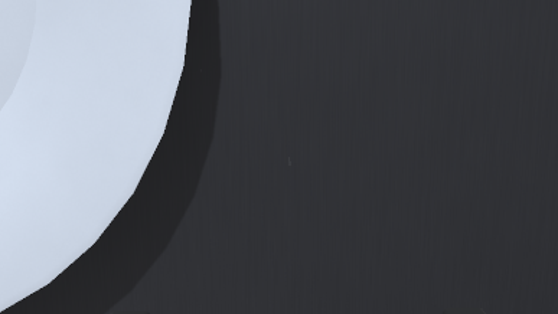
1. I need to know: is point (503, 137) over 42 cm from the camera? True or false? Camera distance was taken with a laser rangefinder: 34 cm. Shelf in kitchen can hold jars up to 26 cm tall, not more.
False.
